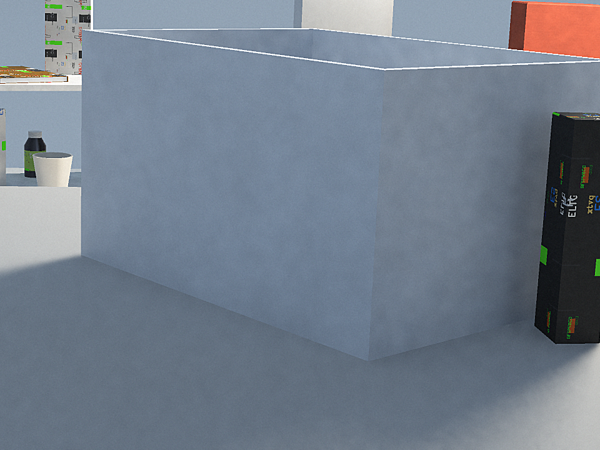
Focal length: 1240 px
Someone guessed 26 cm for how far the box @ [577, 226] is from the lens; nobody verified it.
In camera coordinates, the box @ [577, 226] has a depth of 98 cm.
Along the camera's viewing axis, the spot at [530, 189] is 103 cm out.
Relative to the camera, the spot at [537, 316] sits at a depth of 104 cm.
